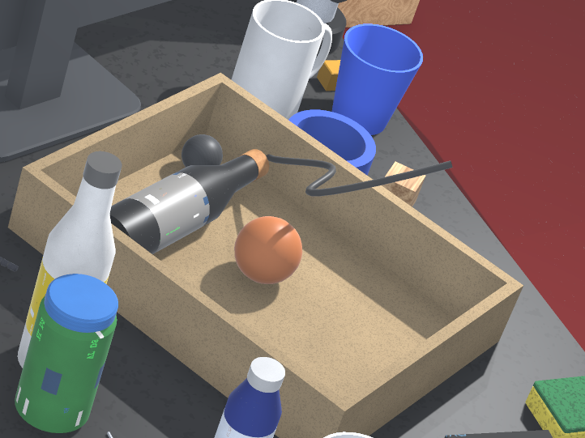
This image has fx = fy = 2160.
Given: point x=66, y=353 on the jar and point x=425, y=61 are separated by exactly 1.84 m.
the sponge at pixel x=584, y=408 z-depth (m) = 1.77
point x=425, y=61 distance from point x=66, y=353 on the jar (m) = 1.84
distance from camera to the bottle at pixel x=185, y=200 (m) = 1.8
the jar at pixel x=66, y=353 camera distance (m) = 1.57
